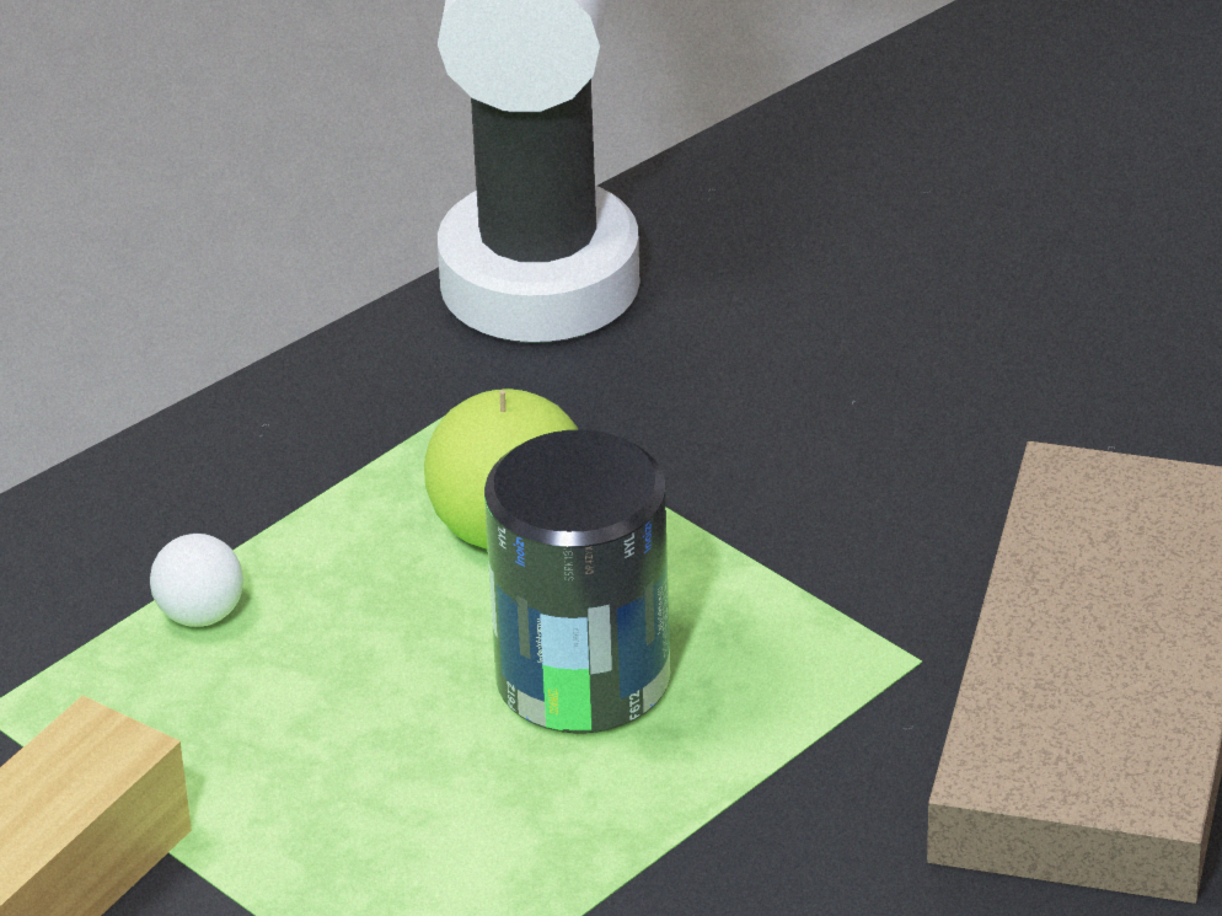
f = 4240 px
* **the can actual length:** 0.13 metres
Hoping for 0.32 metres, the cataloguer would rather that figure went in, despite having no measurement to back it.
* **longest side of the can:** 0.13 metres
